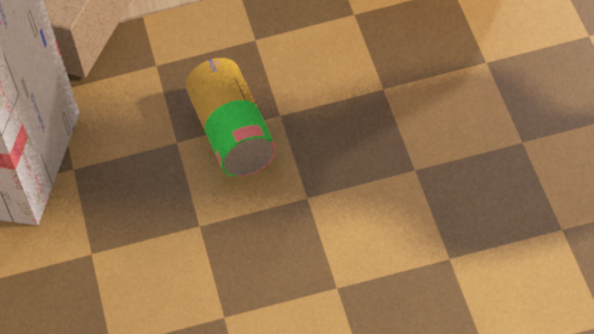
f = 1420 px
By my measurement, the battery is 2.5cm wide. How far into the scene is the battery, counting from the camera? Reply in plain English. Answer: Depth: 61.1cm.
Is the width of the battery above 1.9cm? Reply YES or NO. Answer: YES
